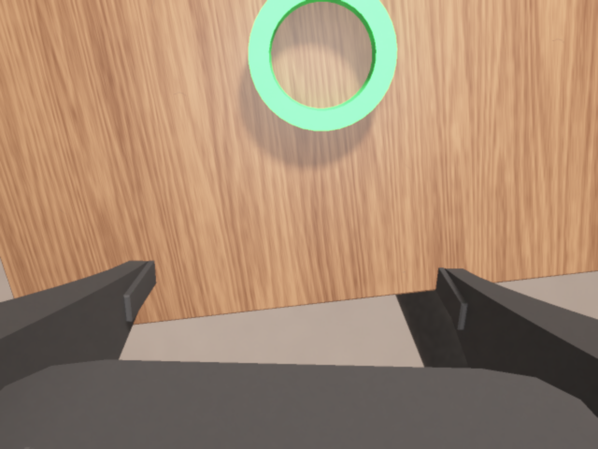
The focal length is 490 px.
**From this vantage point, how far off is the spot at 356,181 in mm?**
397 millimetres

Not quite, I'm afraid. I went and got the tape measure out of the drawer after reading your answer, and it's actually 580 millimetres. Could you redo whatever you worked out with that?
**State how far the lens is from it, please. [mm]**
580 millimetres

